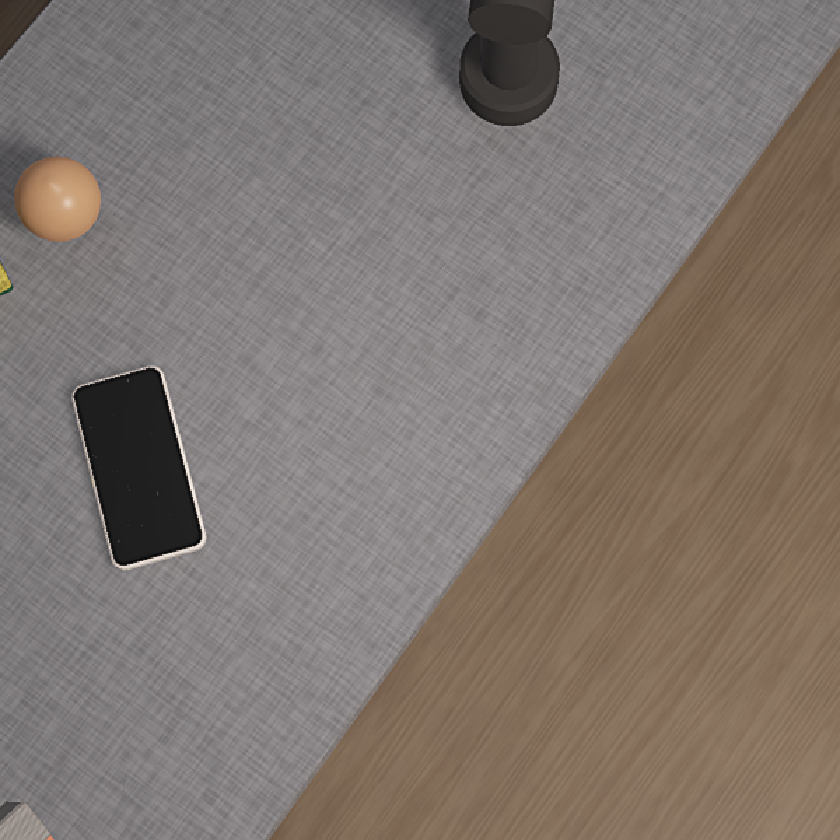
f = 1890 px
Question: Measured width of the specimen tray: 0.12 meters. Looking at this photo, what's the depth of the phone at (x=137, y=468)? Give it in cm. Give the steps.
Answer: Real span ~ 7.2 cm
Opposite edges: (92, 480), (184, 456)
Span in pixels = sqrt((184 - 92)**2 + (480 - 456)**2) = 95 px
Distance from the camera = focal length * real span / span in pixels = 1890 * 7.2 / 95 = 143.2 cm
